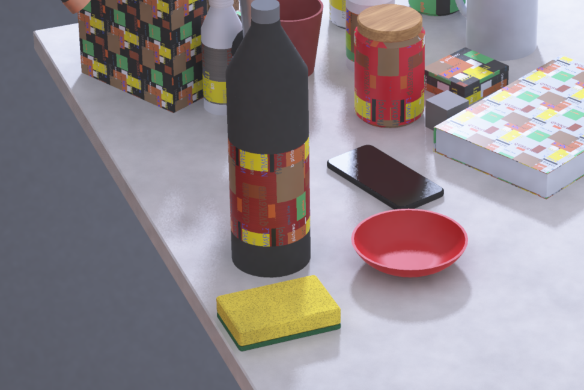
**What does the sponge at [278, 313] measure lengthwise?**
0.12 m

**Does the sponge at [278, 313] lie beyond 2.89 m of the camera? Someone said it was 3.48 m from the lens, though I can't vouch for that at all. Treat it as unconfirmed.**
no

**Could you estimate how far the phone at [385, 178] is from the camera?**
2.74 m

